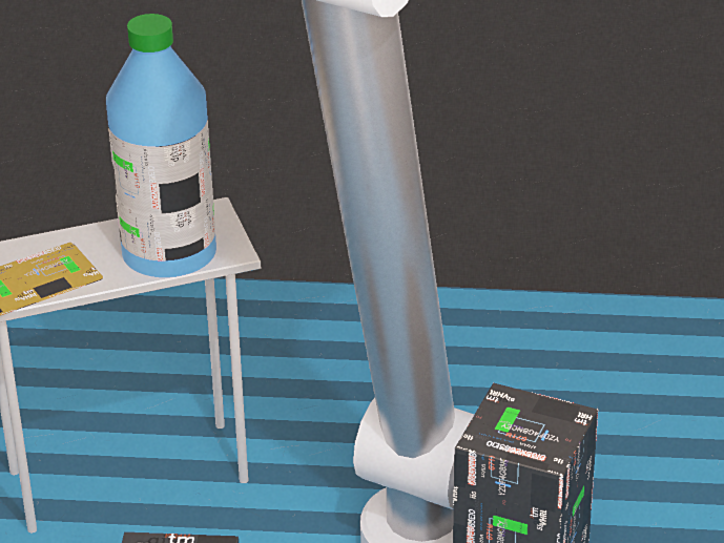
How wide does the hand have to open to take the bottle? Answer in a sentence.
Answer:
Width-wise, the bottle comes in at 0.07 metres.
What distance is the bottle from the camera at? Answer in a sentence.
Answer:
The bottle sits 1.45 metres from the camera.
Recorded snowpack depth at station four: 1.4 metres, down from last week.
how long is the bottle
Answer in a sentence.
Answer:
The overall length of the bottle works out to 0.19 metres.
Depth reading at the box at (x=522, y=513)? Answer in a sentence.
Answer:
The scene depth at the box at (x=522, y=513) is 1.4 metres.
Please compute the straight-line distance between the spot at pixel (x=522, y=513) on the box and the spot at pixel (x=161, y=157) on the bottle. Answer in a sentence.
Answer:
The spot at pixel (x=522, y=513) on the box and the spot at pixel (x=161, y=157) on the bottle are 0.35 metres apart.
